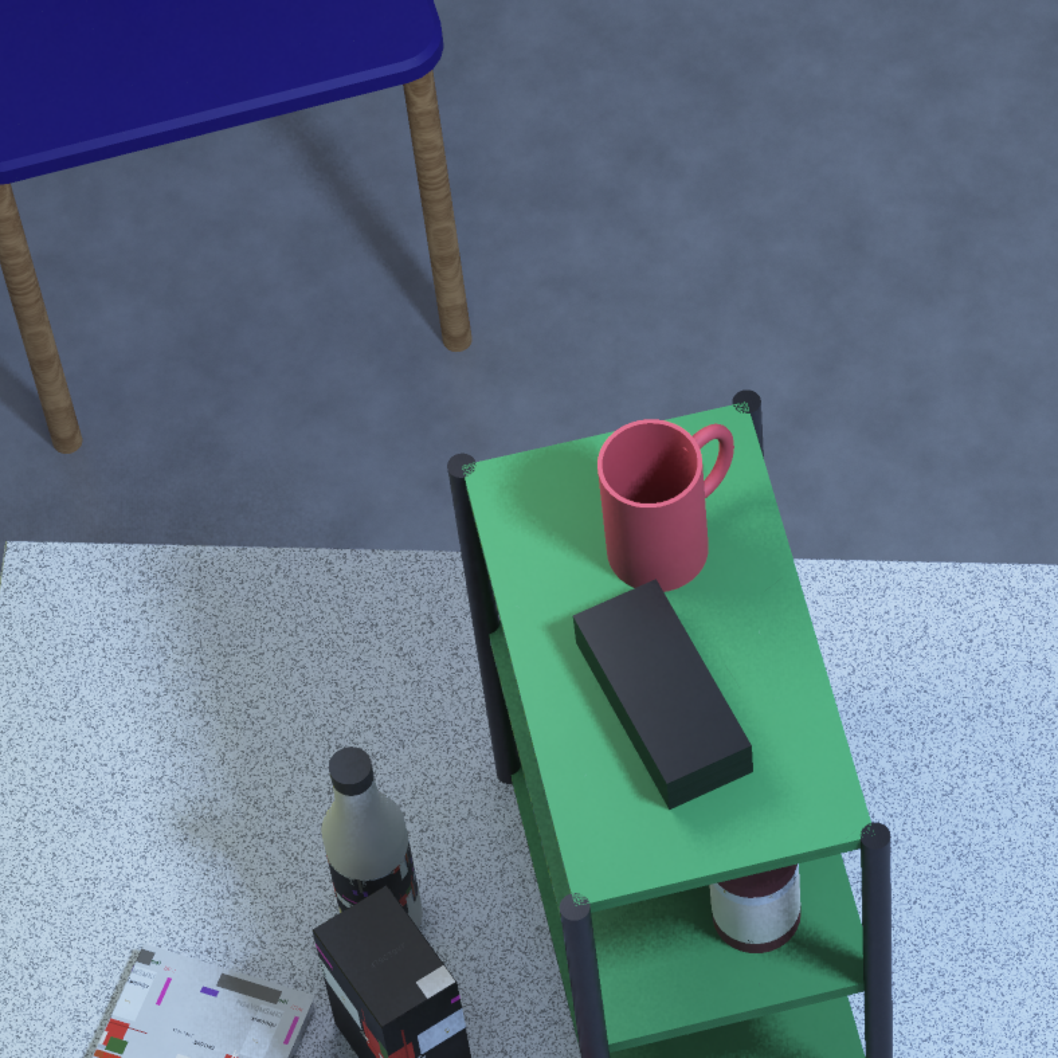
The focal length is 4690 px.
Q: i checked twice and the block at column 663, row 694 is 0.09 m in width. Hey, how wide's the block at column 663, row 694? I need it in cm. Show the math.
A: Physical span ≈ 9.0 cm (your figure)
So the width is 9.0 cm.
